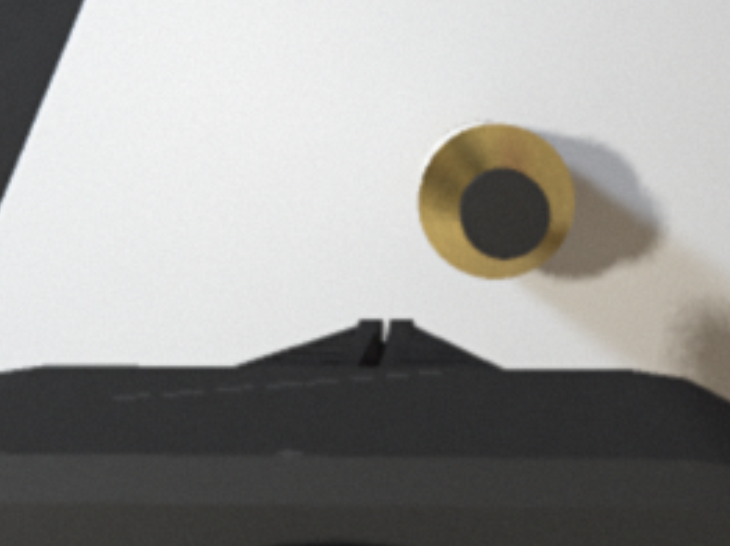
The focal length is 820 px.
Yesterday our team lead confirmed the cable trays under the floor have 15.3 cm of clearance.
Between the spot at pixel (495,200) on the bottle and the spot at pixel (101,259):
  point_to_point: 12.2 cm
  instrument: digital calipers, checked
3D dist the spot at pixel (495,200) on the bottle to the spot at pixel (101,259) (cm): 12.2
